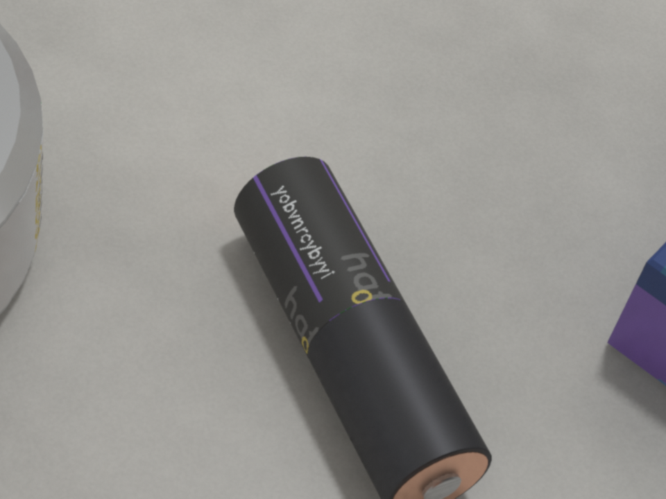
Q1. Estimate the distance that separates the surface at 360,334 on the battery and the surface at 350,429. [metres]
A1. approx. 0.017 m

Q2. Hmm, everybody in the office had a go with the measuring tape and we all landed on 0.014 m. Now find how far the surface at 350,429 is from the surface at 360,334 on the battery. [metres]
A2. 0.014 m

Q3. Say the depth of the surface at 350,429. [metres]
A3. approx. 0.249 m

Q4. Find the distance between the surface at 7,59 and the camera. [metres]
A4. approx. 0.257 m

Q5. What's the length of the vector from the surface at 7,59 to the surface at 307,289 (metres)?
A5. approx. 0.057 m

